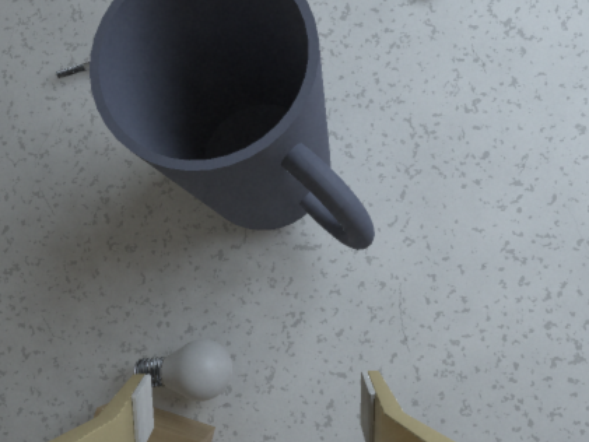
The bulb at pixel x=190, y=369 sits 202 mm from the camera.
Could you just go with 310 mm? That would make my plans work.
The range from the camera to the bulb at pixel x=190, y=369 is 202 mm.
